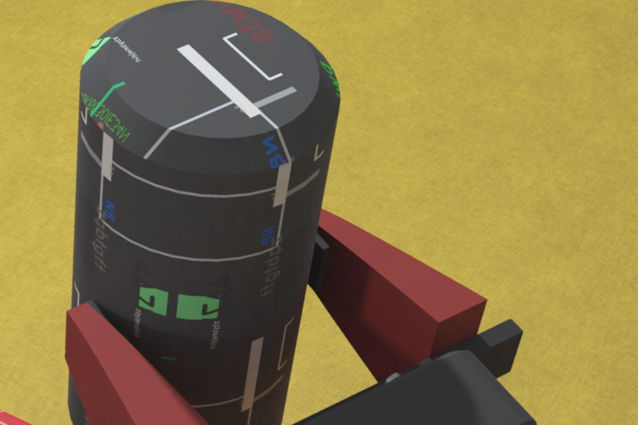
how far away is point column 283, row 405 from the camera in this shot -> 47.9 cm
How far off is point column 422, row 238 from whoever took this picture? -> 200 cm
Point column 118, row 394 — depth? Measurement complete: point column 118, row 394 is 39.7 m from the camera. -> I think there's been a mix-up: it looks like 39.7 cm, not 39.7 m.
